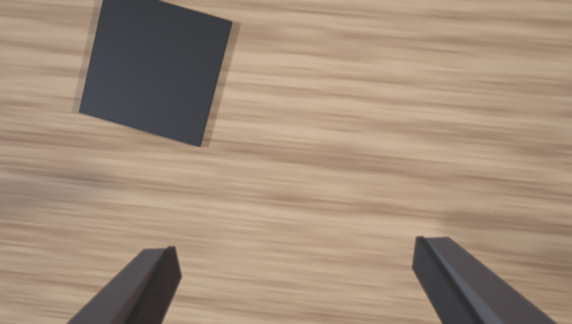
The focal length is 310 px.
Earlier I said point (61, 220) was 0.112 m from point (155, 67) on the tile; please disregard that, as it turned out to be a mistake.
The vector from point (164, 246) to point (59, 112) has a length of 0.091 m.
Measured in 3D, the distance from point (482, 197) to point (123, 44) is 0.202 m.
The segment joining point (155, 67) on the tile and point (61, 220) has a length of 0.1 m.
